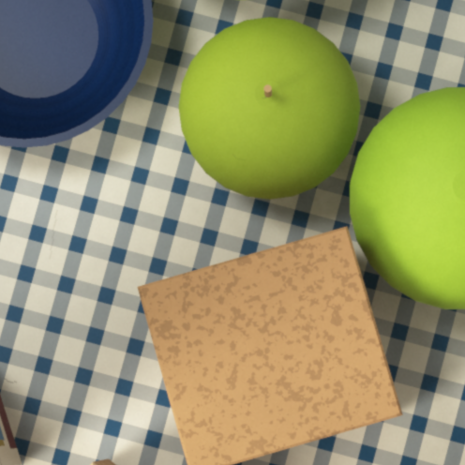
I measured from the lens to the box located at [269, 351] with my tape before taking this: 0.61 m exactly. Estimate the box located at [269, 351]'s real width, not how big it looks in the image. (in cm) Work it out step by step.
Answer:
Depth ≈ 61.0 cm, as given
Edge pixels: (164, 381), (374, 320)
Span in the image = sqrt((374 - 164)^2 + (381 - 320)^2) = 219 px
Focal length ≈ 1870 px
Physical span = depth * span in the image / focal length = 61.0 * 219 / 1870 = 7.1 cm
